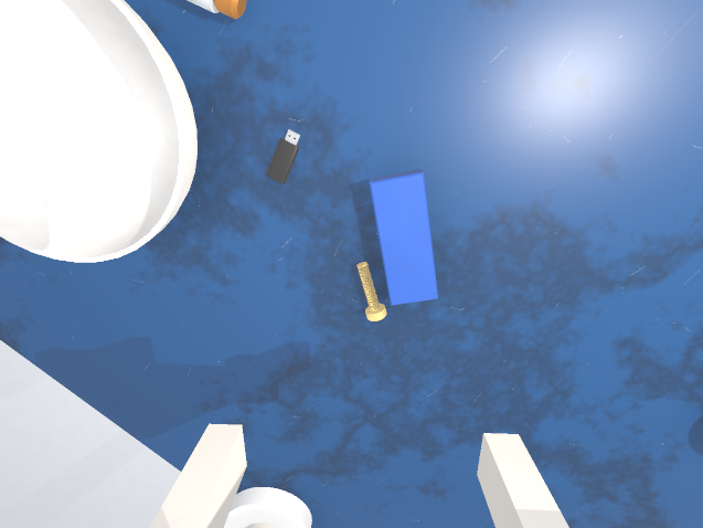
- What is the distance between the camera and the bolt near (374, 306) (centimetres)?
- 24.7 cm.
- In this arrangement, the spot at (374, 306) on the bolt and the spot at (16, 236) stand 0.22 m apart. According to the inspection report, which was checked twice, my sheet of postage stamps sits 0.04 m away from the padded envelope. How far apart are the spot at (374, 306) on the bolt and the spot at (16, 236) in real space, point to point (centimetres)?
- 22 cm.
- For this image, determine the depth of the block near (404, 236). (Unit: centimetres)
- 21.7 cm.
